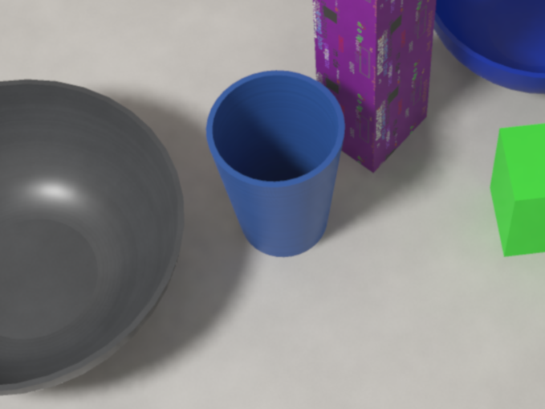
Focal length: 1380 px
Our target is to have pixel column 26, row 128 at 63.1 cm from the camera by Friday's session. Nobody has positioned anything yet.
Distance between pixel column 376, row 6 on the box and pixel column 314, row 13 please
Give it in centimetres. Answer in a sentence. Taking depth into account, pixel column 376, row 6 on the box and pixel column 314, row 13 are 5.5 cm apart.
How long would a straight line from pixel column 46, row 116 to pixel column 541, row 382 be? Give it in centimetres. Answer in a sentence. The segment joining pixel column 46, row 116 and pixel column 541, row 382 has a length of 29.7 cm.
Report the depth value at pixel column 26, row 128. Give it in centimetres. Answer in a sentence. The distance between the lens and pixel column 26, row 128 is 75.3 cm.
